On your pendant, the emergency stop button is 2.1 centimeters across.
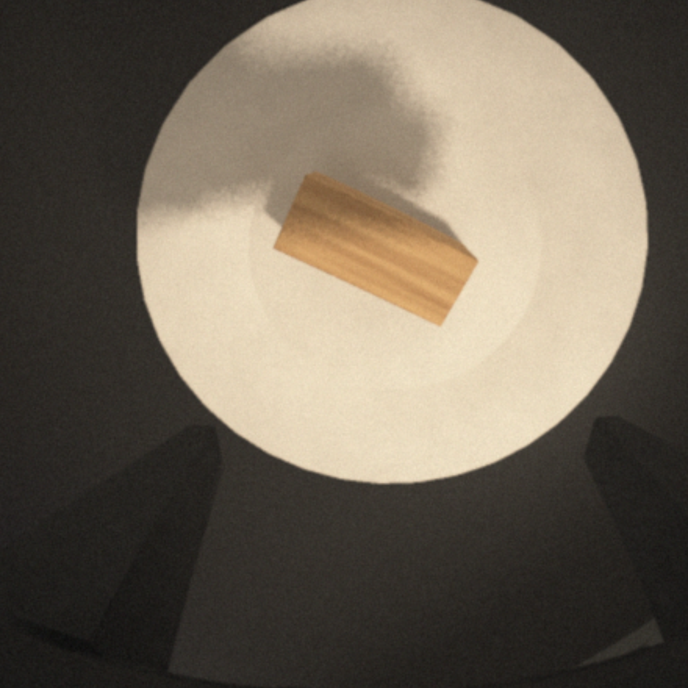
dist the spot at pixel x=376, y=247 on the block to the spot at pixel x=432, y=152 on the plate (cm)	6.3
